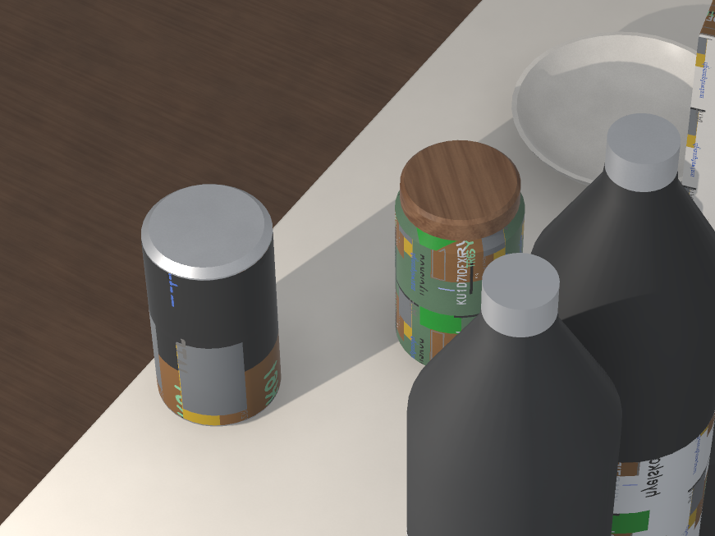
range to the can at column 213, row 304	125 cm
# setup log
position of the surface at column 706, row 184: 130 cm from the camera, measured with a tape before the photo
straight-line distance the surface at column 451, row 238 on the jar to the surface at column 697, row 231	23 cm
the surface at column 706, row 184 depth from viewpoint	130 cm
